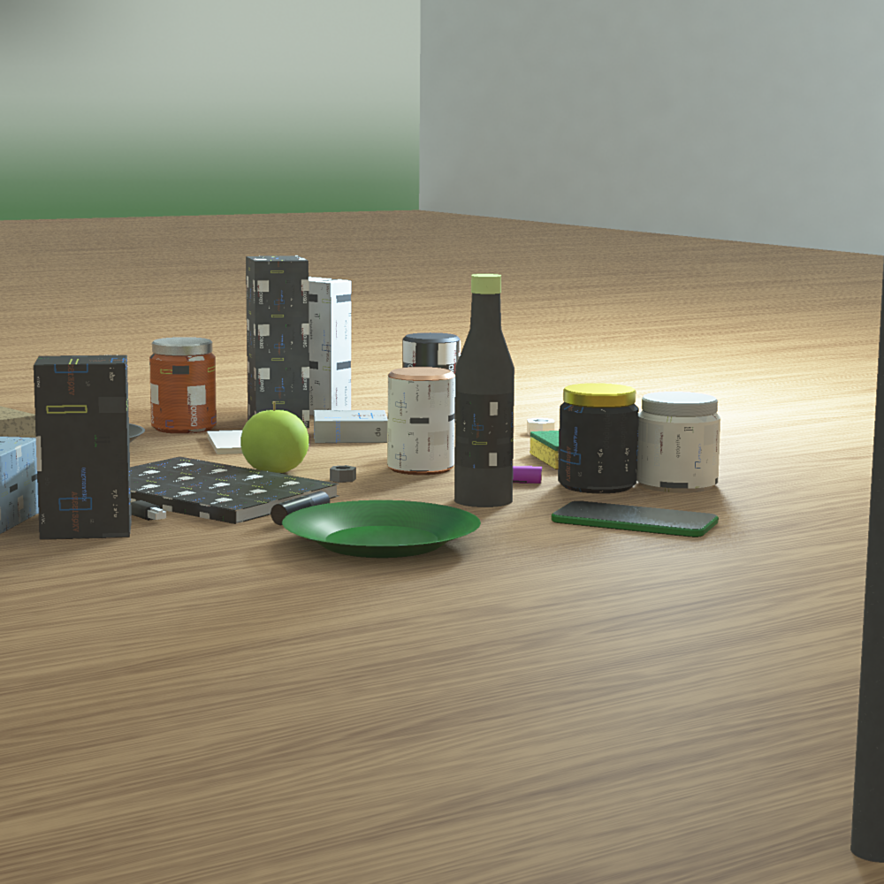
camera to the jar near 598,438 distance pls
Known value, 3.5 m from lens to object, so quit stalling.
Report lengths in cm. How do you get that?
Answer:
Depth = 350.0 cm (given)
There's nothing to calculate: the depth is 350.0 cm.
